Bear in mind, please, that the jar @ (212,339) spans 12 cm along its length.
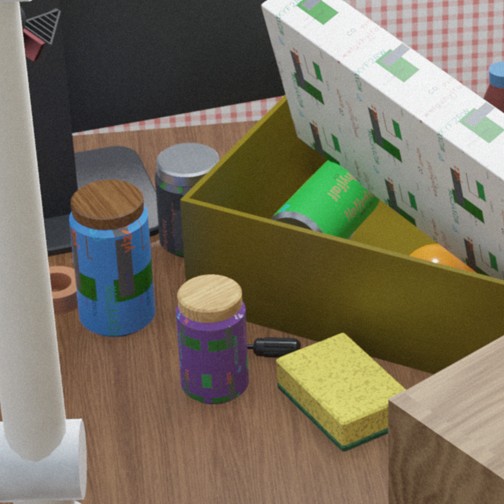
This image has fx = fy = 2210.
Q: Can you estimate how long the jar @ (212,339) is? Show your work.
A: True size ≈ 12.0 cm (from the question)
There's nothing to calculate: the length is 12.0 cm.
